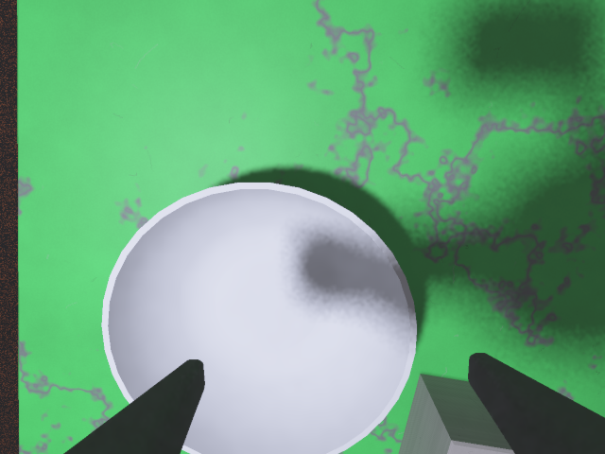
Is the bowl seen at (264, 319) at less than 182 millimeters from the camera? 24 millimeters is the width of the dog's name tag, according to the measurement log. no
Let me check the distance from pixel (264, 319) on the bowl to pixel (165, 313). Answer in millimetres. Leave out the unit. 55
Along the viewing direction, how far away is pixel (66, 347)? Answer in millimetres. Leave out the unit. 237
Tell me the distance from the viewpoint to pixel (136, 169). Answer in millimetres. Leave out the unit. 212
